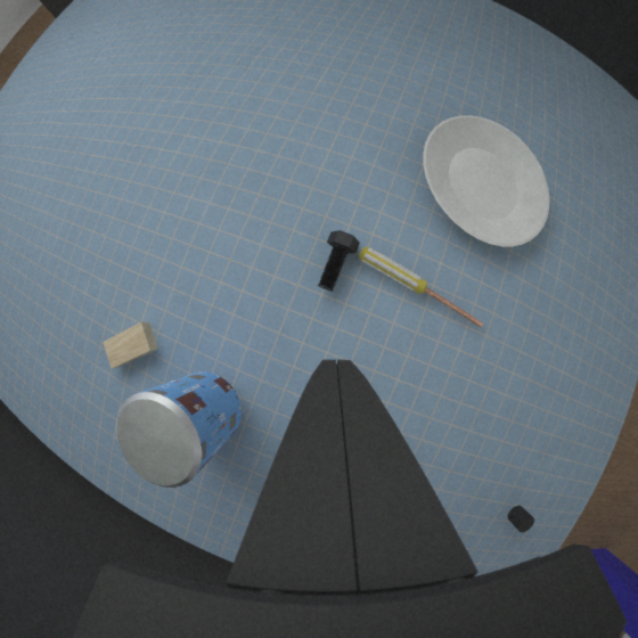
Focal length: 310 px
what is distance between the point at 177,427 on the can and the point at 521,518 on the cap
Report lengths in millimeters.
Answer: 372
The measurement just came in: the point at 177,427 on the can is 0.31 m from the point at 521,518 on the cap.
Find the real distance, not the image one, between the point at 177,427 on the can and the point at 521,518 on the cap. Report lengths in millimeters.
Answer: 310
